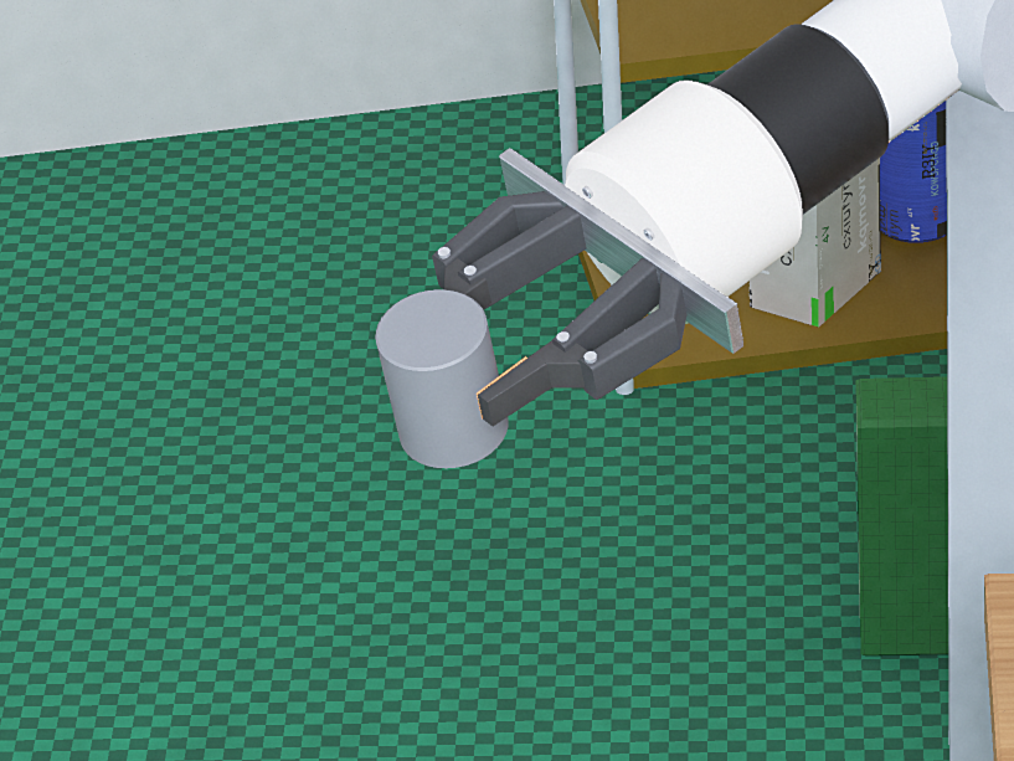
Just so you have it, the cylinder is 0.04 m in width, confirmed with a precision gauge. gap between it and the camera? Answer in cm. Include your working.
True size ~ 4.0 cm (given)
Edges: (389, 391), (495, 366)
Size in the image = sqrt((495 - 389)**2 + (391 - 366)**2) = 109 px
Focal length ~ 5140 px
Distance from the camera = focal length * true size / size in the image = 5140 * 4.0 / 109 = 188.6 cm
